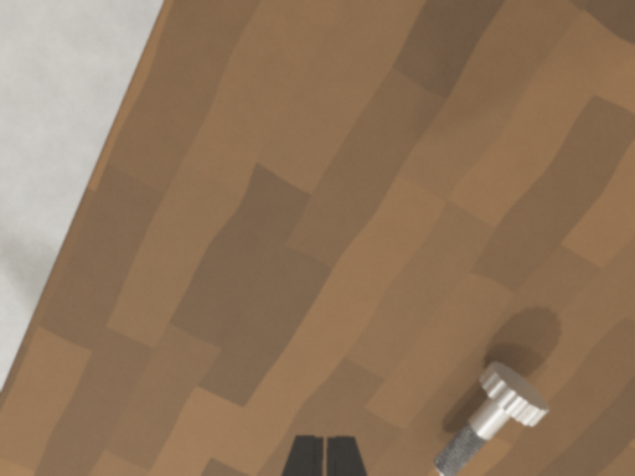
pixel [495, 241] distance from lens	25.1 cm
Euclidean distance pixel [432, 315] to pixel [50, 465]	27.9 cm
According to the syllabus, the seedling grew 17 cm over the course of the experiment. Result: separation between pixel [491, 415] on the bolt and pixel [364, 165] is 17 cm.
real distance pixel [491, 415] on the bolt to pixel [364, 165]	17 cm
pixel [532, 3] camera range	21.8 cm
